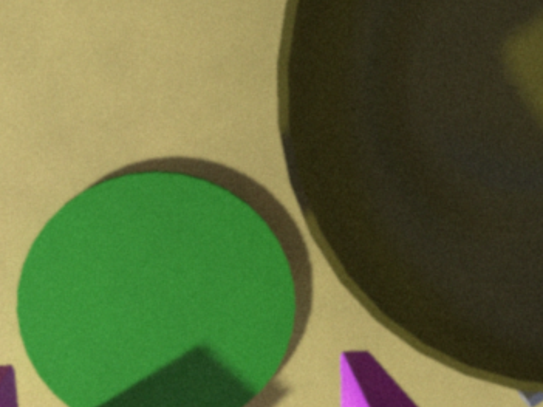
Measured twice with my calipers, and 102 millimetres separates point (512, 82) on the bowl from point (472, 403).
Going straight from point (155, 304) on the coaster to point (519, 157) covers 116 millimetres.
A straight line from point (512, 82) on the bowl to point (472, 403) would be 102 millimetres long.
